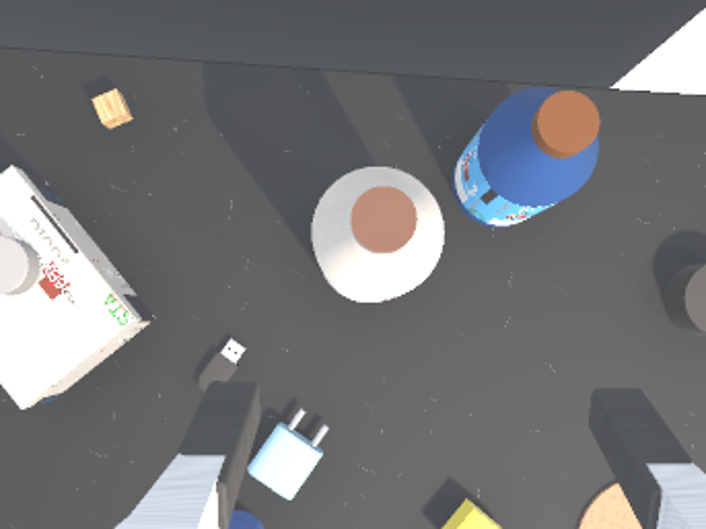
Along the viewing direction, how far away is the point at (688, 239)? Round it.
55cm.

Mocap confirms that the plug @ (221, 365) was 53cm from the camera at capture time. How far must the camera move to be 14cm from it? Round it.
39cm.

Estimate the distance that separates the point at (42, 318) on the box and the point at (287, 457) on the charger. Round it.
18cm.

